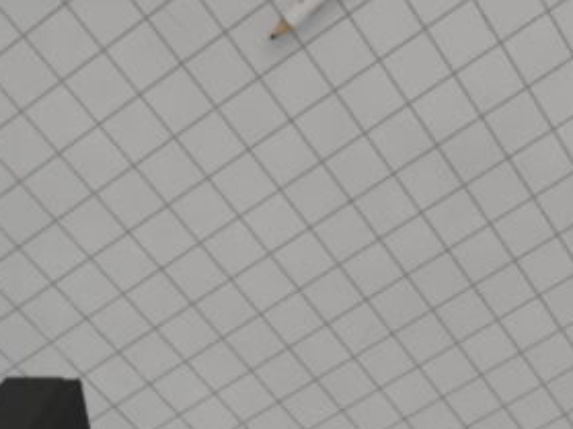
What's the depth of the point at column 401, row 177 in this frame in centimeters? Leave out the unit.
26.9
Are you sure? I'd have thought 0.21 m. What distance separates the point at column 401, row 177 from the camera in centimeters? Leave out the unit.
26.9
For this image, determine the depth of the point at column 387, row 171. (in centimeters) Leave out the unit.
26.8
